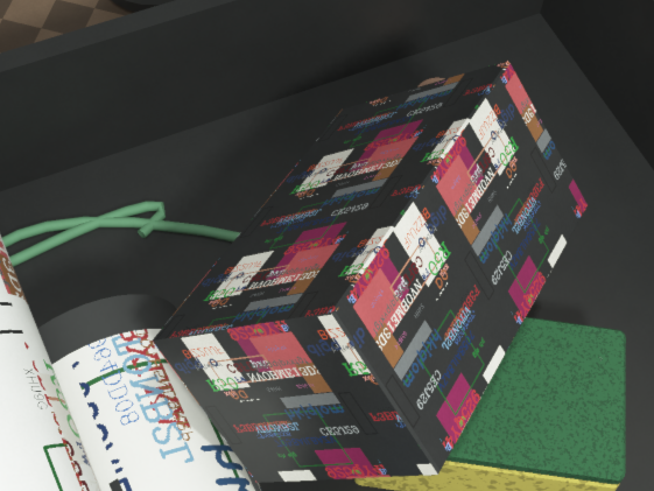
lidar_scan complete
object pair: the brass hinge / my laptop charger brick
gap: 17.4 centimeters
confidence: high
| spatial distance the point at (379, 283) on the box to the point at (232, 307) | 4.9 centimeters |
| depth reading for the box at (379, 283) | 37.2 centimeters |
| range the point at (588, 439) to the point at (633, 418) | 5.6 centimeters |
